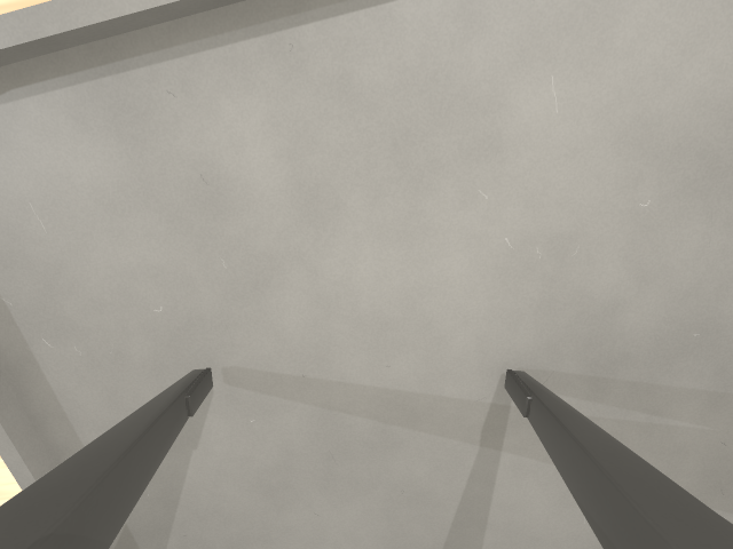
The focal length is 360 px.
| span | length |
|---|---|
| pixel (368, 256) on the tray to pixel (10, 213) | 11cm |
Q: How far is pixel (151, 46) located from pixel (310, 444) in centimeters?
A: 13.6cm
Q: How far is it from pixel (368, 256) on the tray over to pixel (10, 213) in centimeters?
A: 11cm
